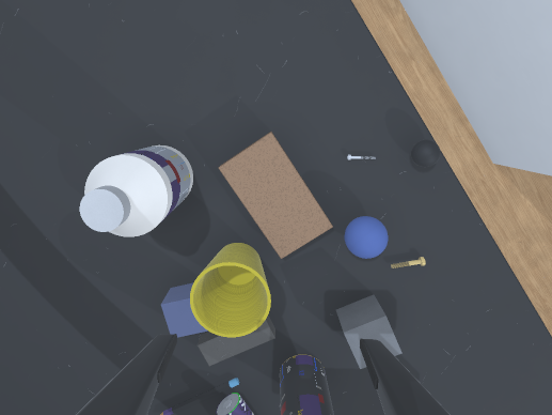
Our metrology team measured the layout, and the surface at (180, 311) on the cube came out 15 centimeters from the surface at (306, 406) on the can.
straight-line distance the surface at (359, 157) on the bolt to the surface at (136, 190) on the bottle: 22 centimeters
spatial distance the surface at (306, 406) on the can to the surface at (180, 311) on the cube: 15 centimeters
